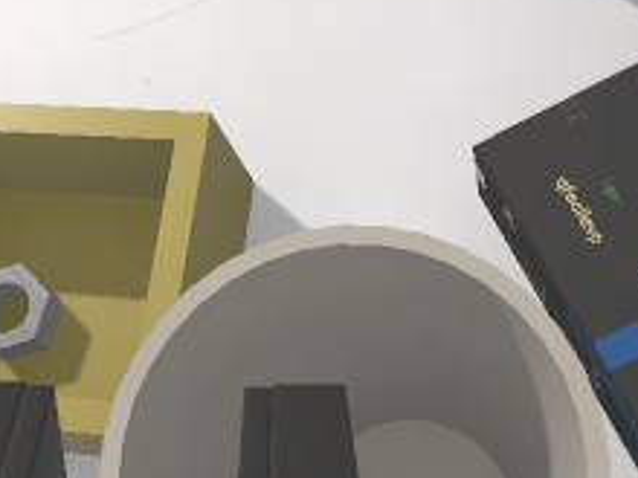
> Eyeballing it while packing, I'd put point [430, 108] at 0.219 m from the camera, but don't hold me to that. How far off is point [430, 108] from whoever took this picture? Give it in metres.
0.282
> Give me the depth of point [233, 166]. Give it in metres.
0.265
